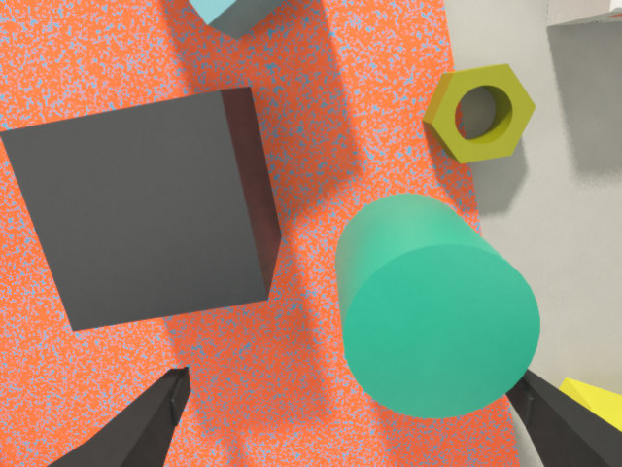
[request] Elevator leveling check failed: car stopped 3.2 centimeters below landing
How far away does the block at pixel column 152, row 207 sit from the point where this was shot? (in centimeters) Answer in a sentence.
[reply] The block at pixel column 152, row 207 sits 10.8 centimeters from the camera.
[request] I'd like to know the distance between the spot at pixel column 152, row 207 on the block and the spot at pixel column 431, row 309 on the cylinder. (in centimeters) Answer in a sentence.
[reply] The vector from the spot at pixel column 152, row 207 on the block to the spot at pixel column 431, row 309 on the cylinder has a length of 6.9 centimeters.
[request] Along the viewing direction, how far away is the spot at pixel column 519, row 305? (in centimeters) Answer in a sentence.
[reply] The spot at pixel column 519, row 305 has a depth from the camera of 11.3 centimeters.
